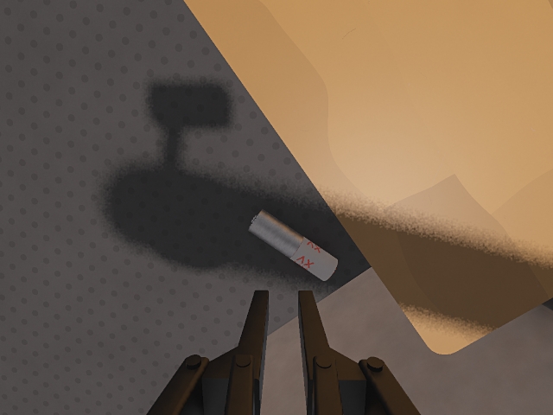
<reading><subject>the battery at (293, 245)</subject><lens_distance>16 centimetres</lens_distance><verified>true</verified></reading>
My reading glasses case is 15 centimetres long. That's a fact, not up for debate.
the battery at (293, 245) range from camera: 16 centimetres.
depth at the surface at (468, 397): 31.8 centimetres.
